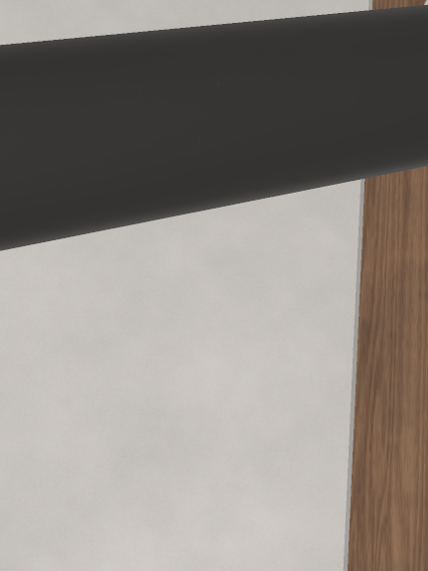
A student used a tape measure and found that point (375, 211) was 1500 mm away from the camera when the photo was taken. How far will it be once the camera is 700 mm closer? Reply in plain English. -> Going by the figure you gave, it's 800 mm.
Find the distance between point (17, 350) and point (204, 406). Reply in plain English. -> From point (17, 350) to point (204, 406) it is 85 mm.
